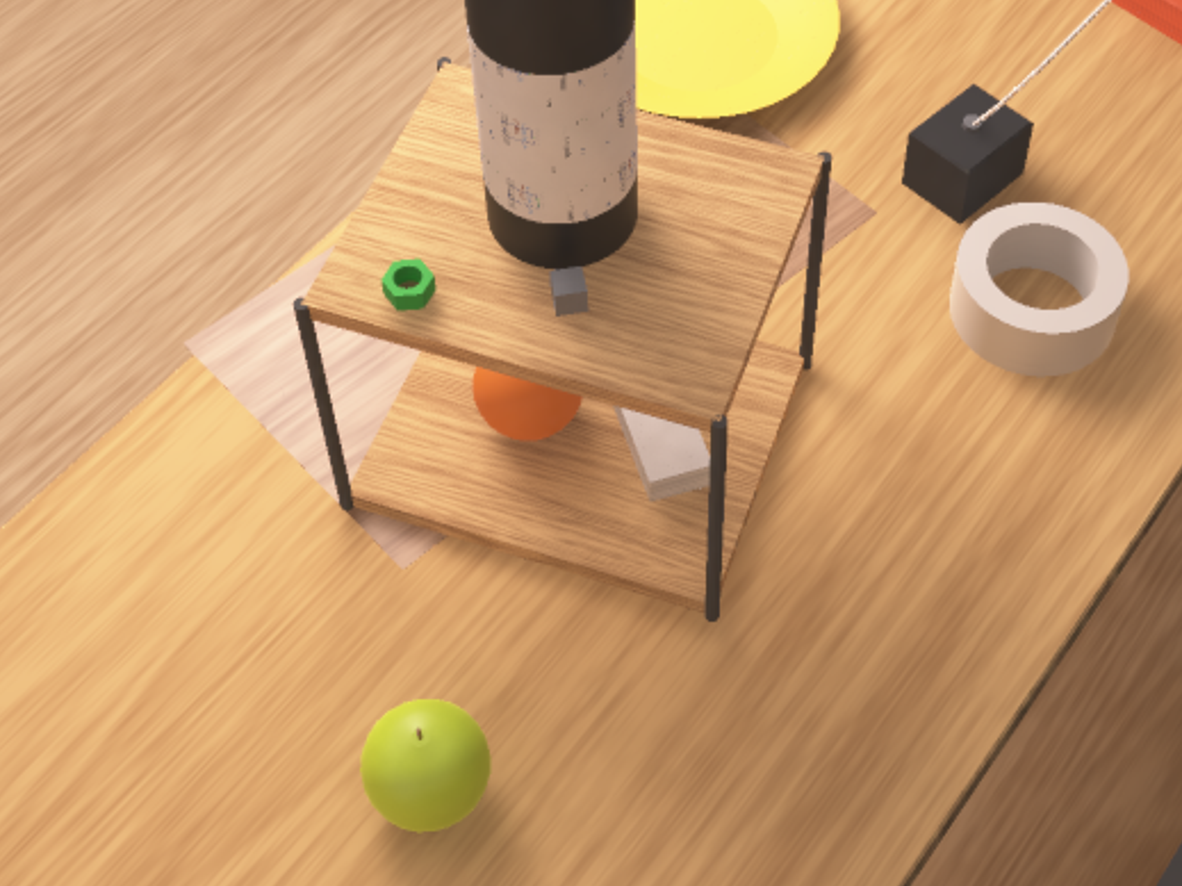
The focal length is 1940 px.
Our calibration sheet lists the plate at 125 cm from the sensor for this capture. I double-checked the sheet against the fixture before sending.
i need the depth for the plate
125 cm.

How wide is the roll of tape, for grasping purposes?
About 9 cm.

